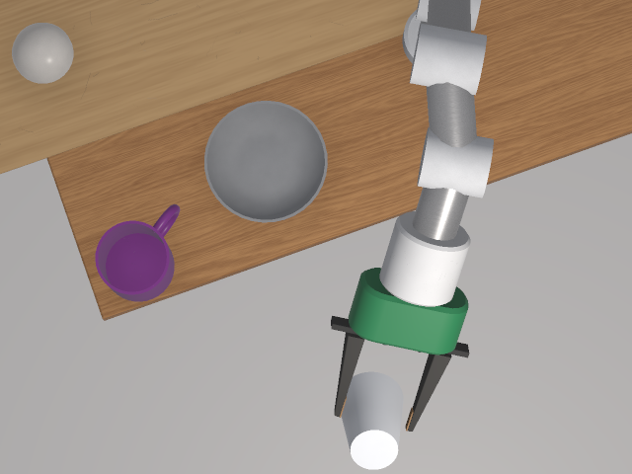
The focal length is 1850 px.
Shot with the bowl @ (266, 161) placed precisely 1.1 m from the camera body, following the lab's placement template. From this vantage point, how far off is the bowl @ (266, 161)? 1.1 m.
